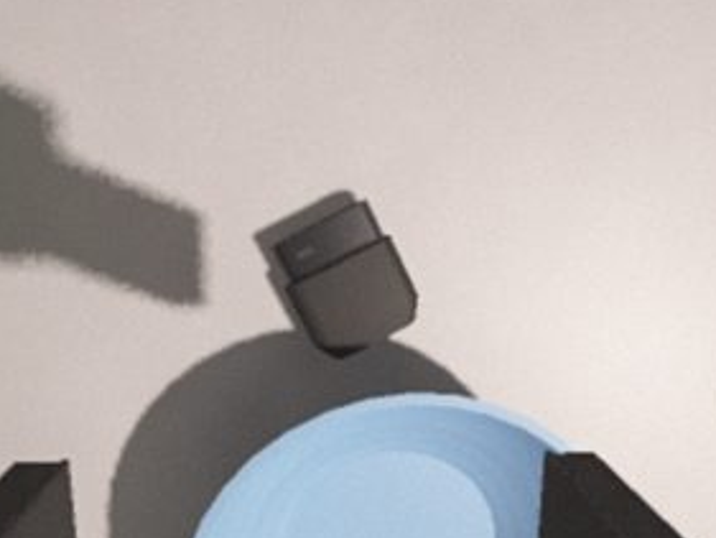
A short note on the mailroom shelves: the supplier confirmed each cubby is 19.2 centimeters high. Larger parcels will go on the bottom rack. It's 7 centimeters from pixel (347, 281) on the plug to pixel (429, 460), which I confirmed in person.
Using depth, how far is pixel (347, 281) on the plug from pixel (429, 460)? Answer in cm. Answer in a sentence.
That's given as 7 centimeters.
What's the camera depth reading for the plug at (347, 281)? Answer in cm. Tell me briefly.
21.4 centimeters.
